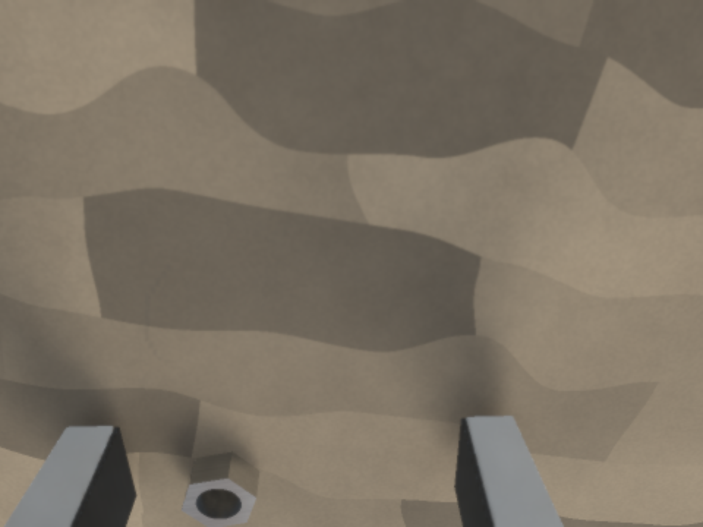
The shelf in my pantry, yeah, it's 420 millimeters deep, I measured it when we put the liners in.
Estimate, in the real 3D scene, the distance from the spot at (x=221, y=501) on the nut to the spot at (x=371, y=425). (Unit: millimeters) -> 34
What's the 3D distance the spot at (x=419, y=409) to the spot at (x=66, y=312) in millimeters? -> 65
